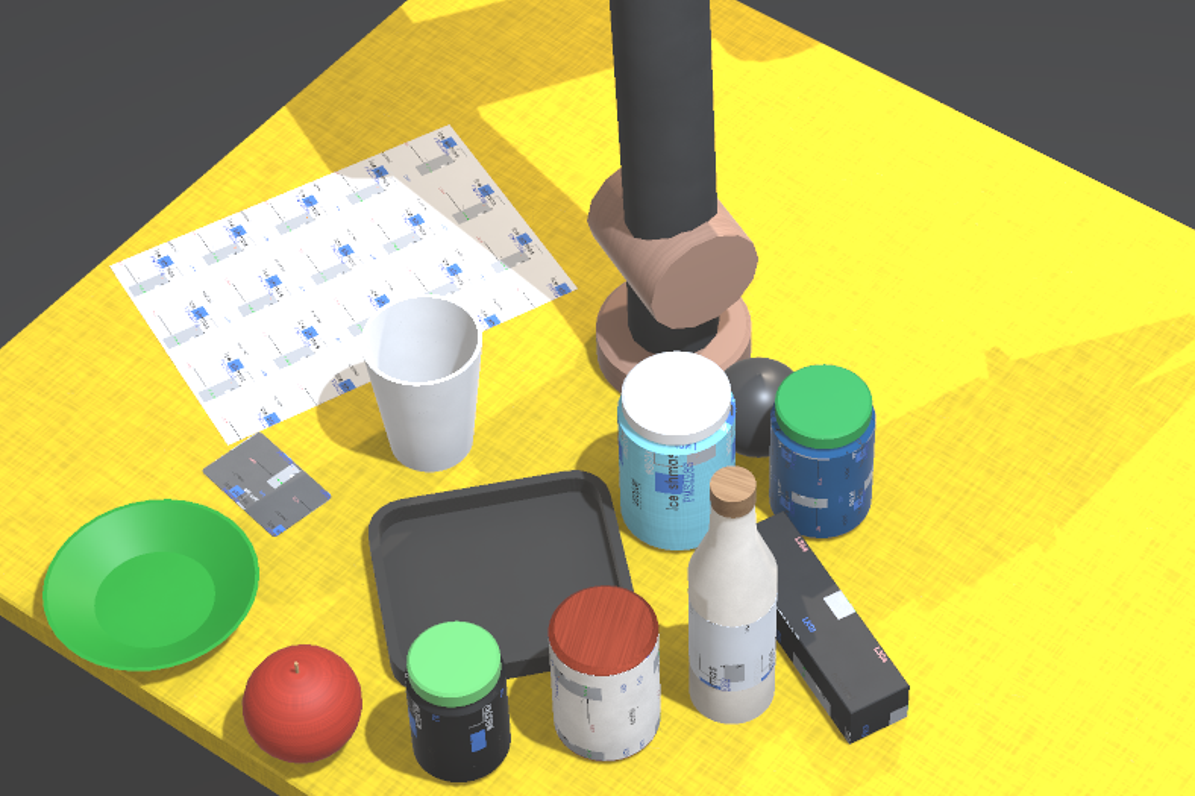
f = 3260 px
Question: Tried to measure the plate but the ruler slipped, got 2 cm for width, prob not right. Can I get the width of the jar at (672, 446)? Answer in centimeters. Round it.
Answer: 8 cm.

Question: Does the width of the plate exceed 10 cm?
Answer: Yep.

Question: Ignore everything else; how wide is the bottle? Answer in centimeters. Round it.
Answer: 6 cm.

